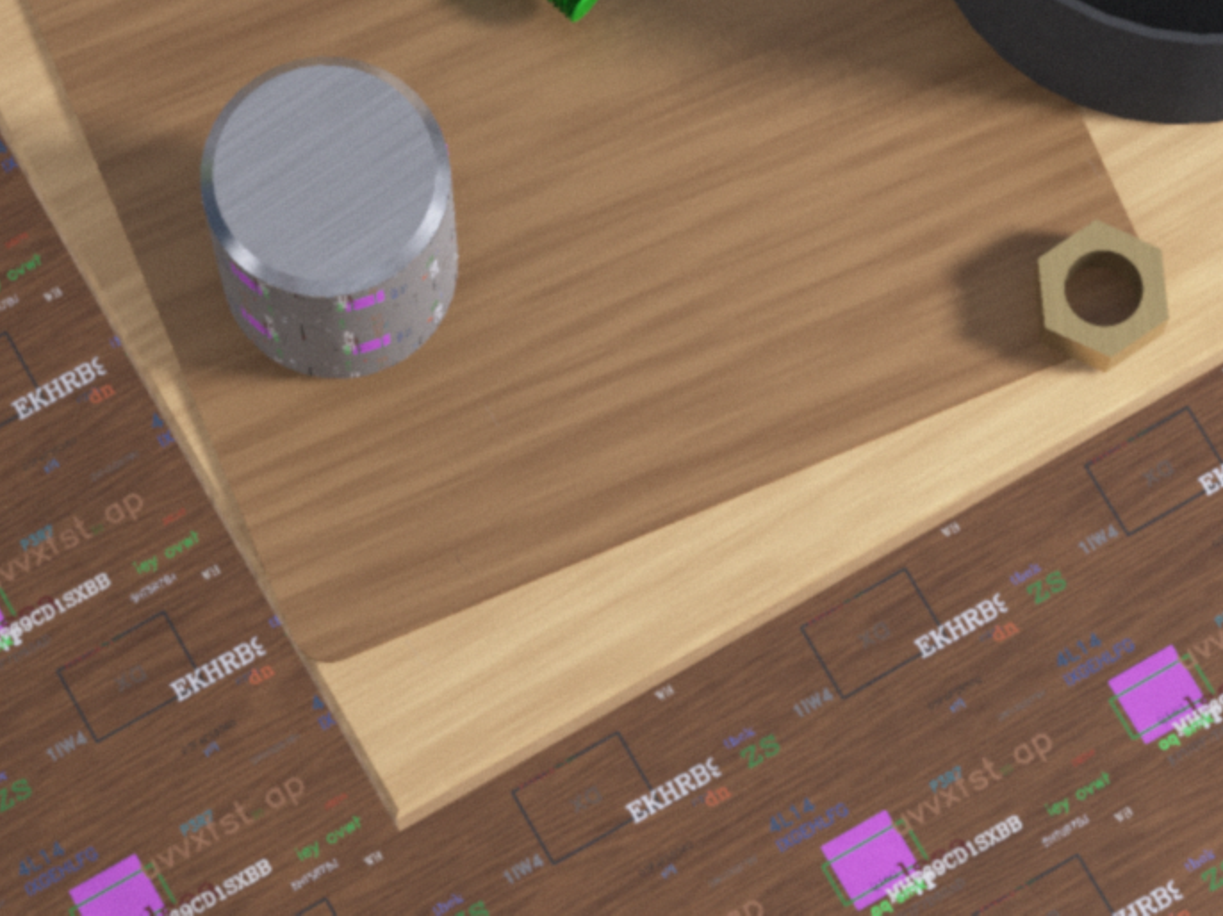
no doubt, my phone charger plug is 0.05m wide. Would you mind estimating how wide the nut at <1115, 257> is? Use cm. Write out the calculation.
Depth ≈ 174.3 cm
Edge pixels: (1036, 267), (1165, 325)
Span in the image = √((1165 - 1036)² + (325 - 267)²) = 141 px
Focal length ≈ 5630 px
Physical span = depth × span in the image / focal length = 174.3 × 141 / 5630 = 4.4 cm
